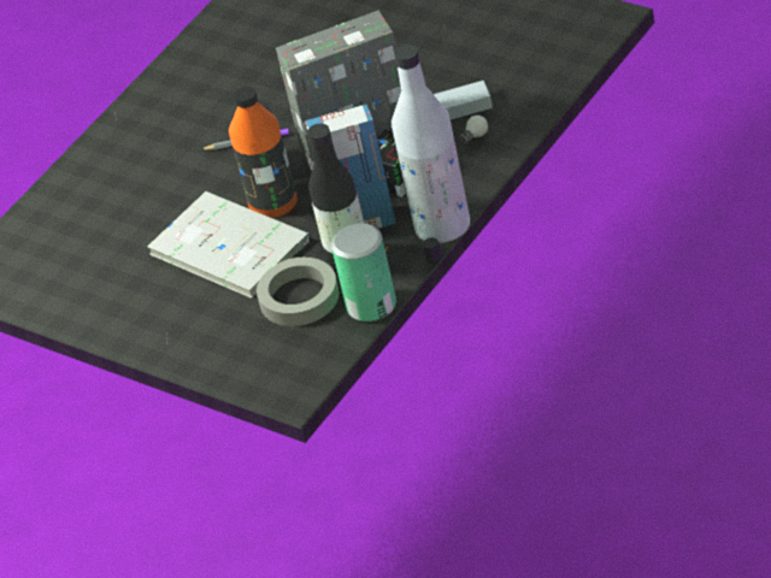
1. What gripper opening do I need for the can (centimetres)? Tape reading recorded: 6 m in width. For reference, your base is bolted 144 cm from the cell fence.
6 m can't be right. It looks like about 6 cm.
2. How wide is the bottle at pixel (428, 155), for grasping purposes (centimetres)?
7 cm.
